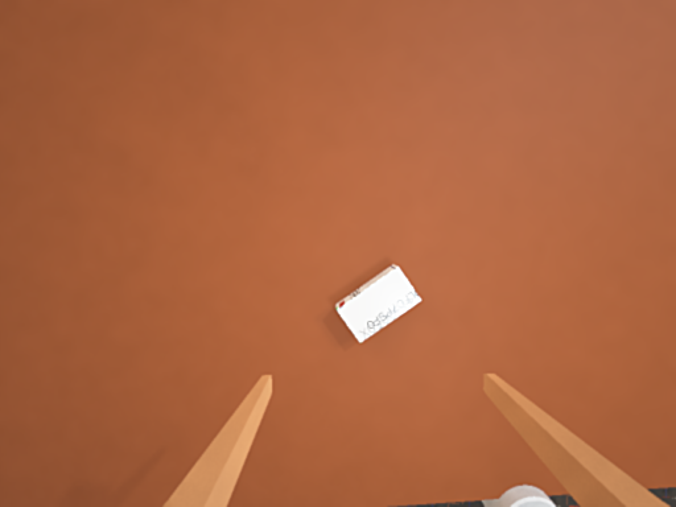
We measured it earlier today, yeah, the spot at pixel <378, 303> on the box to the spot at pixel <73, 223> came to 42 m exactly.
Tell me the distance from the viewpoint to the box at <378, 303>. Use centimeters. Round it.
34 centimetres
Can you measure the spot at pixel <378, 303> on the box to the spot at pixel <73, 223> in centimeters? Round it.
That 42 m doesn't fit this picture. I'd estimate 42 centimetres.
